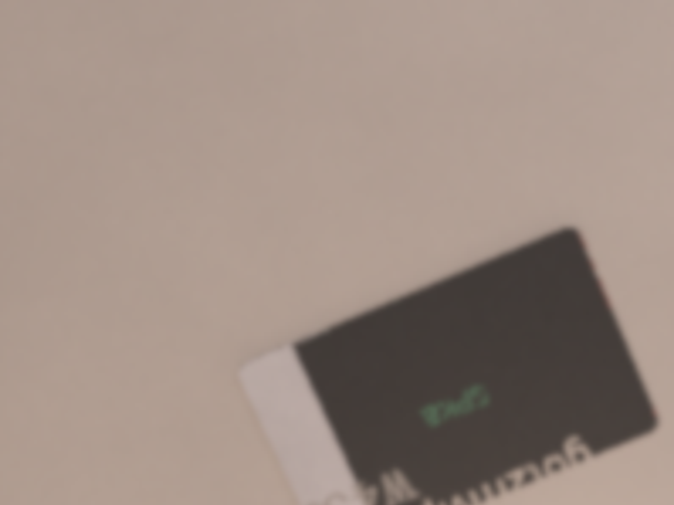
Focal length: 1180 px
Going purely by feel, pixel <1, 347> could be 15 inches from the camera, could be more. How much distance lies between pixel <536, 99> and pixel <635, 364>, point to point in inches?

2.6

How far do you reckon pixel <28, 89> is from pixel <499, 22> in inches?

4.2

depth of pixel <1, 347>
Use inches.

11.1

